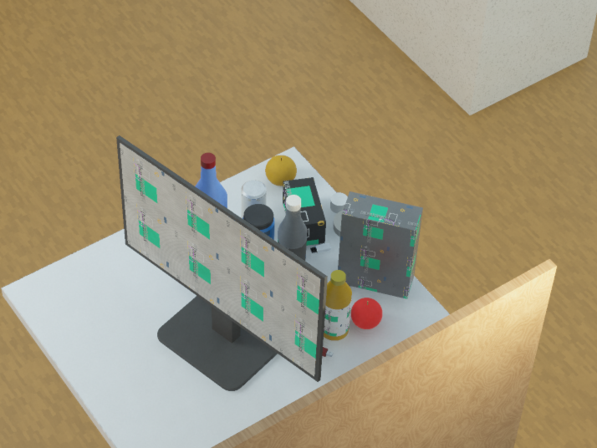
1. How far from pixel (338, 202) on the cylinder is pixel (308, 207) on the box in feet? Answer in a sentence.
Pixel (308, 207) on the box and pixel (338, 202) on the cylinder are 0.3 ft apart.
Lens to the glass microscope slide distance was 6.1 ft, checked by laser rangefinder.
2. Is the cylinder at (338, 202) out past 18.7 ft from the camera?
nope
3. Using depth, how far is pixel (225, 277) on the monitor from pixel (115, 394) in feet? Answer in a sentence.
The Euclidean distance from pixel (225, 277) on the monitor to pixel (115, 394) measures 1.1 ft.
